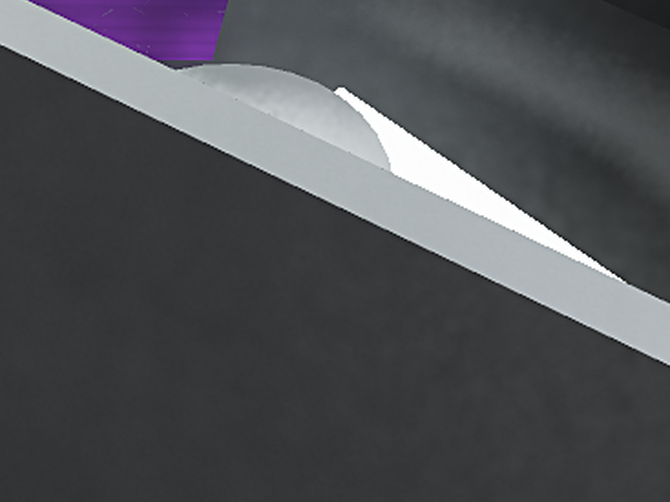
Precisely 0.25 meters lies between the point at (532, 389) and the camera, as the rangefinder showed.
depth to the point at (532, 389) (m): 0.25
